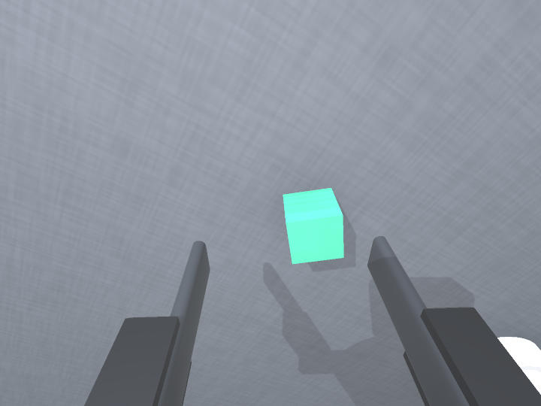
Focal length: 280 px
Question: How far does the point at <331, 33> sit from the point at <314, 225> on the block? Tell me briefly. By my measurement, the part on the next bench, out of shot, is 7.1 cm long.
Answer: About 8.6 cm apart.

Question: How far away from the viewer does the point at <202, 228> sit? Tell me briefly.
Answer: About 17.2 cm.

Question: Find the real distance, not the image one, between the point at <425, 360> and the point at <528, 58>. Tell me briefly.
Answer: It's about 13.9 cm.

